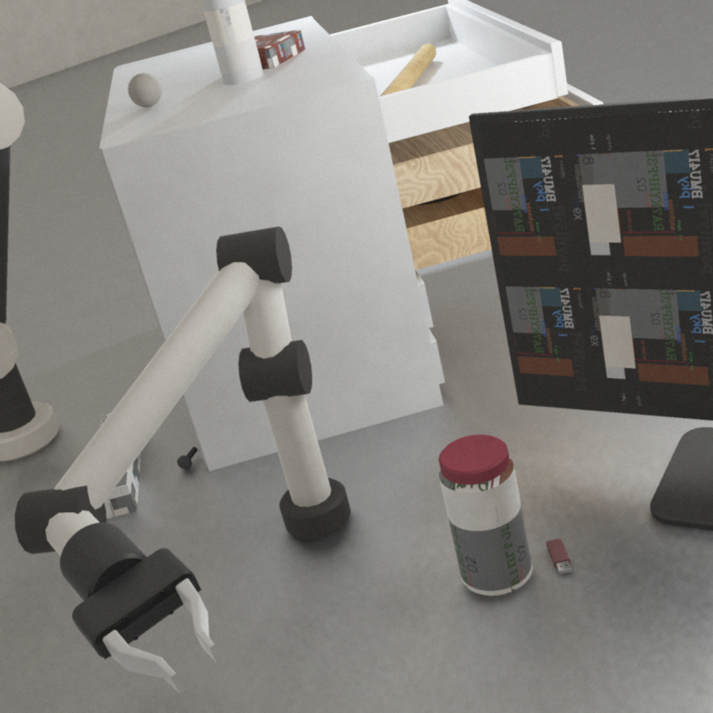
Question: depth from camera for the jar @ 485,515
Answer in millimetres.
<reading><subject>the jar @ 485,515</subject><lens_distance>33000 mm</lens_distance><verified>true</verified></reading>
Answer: That 33000 mm doesn't fit this picture. I'd estimate 981 mm.

